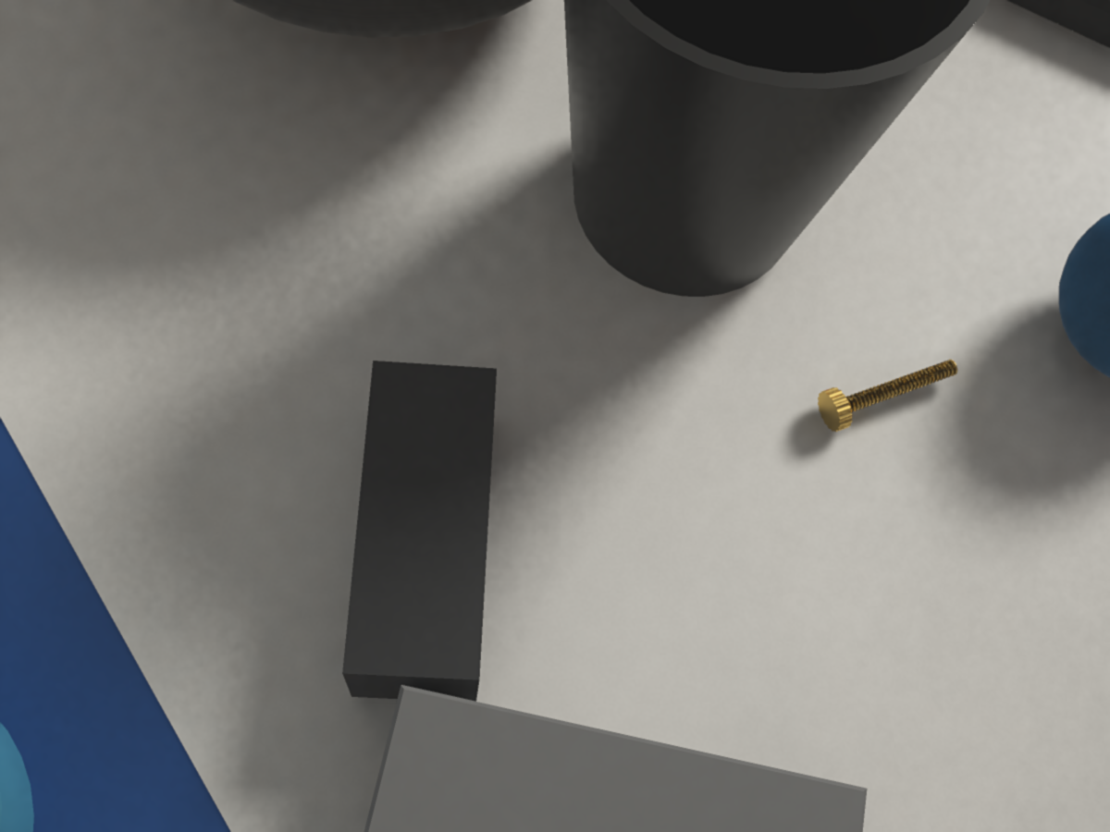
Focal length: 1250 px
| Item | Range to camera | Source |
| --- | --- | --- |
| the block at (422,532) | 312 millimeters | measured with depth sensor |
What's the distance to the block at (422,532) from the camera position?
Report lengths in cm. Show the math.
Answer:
Distance from the camera = 31.2 cm (from the question)
No estimate is needed, so the answer is 31.2 cm.
